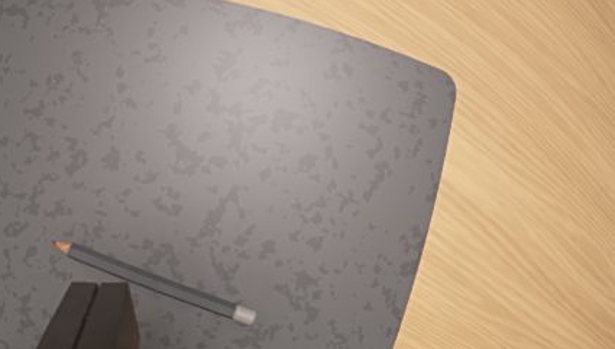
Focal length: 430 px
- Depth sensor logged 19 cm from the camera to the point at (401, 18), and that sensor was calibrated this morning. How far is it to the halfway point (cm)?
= 9.5
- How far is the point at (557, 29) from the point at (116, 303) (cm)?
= 25.7
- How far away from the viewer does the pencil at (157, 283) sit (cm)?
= 15.7
